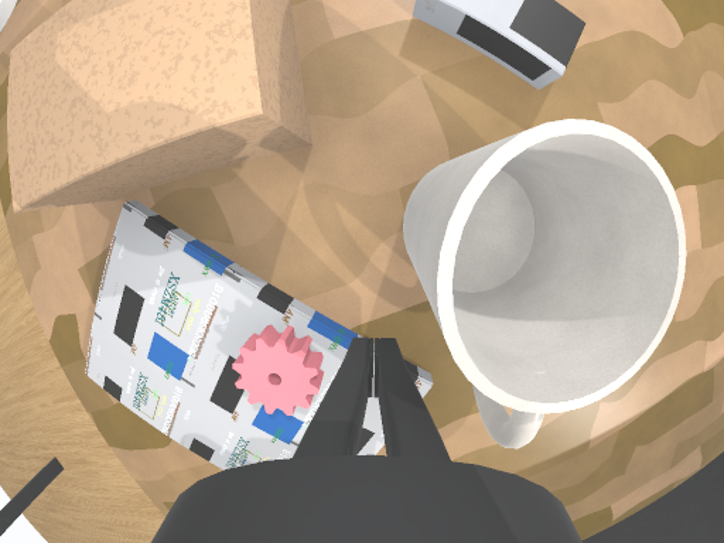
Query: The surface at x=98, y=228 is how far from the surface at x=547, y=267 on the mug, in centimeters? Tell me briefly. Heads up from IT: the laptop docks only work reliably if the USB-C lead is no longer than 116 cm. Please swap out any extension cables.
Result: roughly 23.6 centimetres
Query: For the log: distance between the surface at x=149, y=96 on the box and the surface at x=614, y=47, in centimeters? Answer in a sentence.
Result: It's about 21.7 centimetres.
